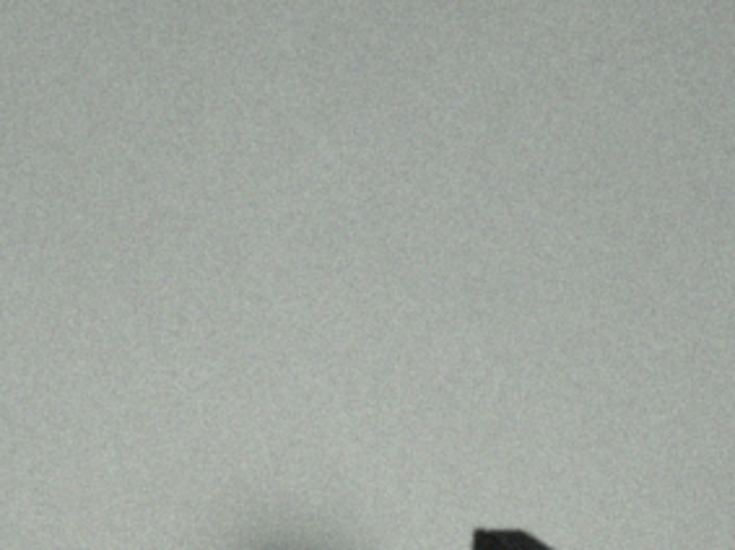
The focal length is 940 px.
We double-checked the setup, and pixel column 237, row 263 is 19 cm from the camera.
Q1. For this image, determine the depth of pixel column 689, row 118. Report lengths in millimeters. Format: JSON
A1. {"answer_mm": 196}

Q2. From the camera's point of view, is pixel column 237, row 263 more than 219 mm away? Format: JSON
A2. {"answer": false}

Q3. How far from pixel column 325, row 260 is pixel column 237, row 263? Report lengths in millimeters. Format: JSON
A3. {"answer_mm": 18}

